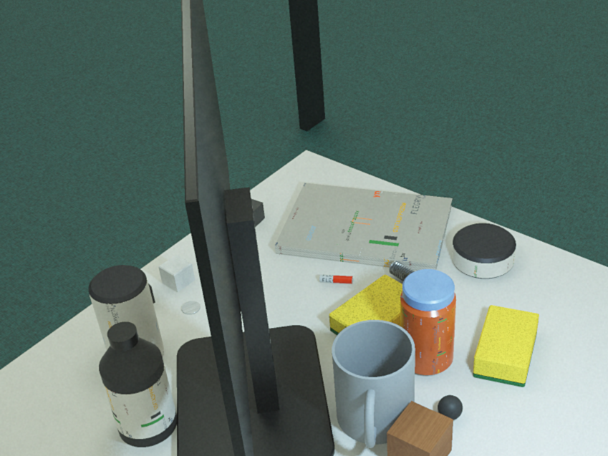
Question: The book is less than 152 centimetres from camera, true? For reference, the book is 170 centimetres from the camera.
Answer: nope

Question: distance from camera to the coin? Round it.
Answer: 156 centimetres

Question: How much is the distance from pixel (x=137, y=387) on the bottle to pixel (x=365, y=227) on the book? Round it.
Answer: 60 centimetres

